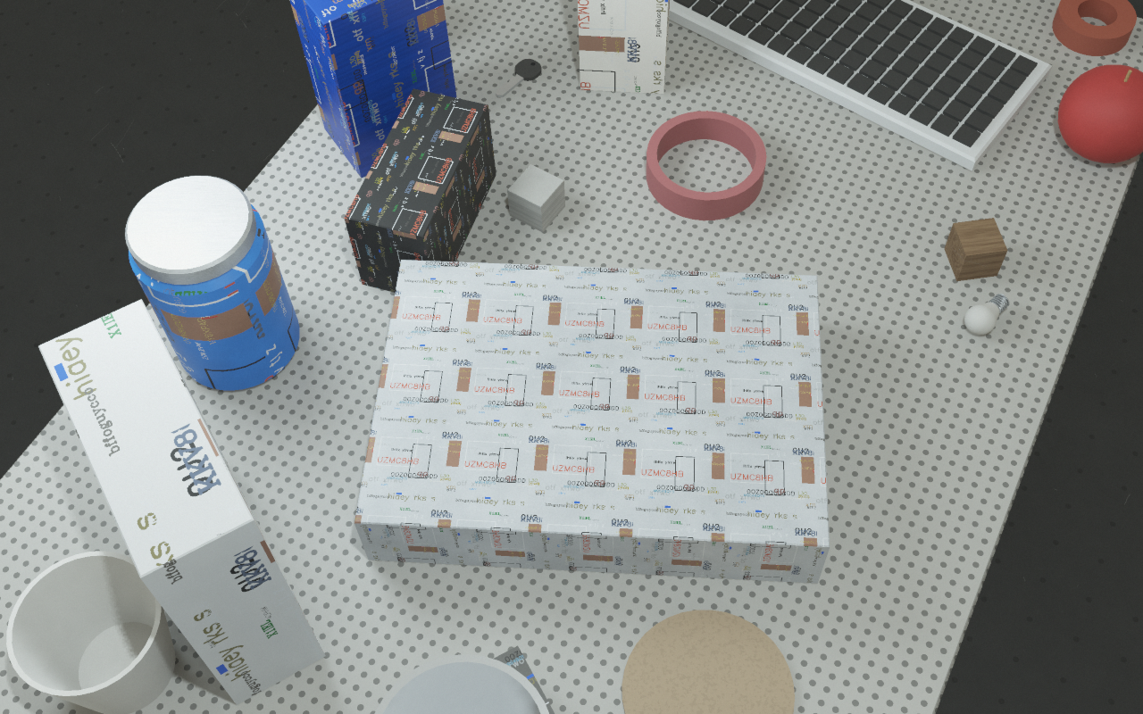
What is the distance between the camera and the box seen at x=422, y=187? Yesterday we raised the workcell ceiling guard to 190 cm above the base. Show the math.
Real size ~ 15.2 cm
Endpoints: (377, 288), (464, 100)
Size in the image = sqrt((464 - 377)**2 + (288 - 100)**2) = 207 px
Focal length ~ 1280 px
Depth = focal length * real size / size in the image = 1280 * 15.2 / 207 = 94.0 cm
